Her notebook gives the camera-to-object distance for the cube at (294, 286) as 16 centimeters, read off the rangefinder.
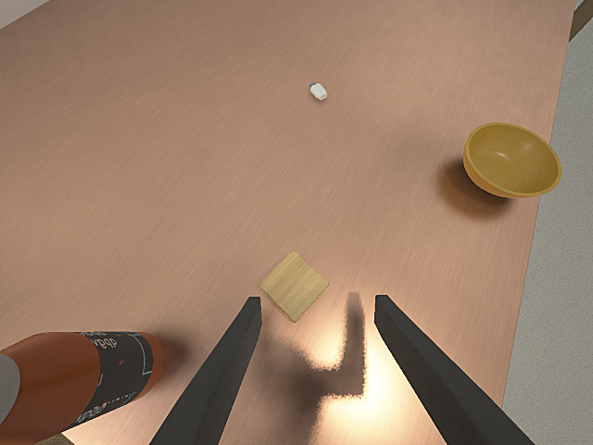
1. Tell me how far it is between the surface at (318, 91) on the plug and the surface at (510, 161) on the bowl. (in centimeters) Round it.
20
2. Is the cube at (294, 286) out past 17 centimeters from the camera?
no
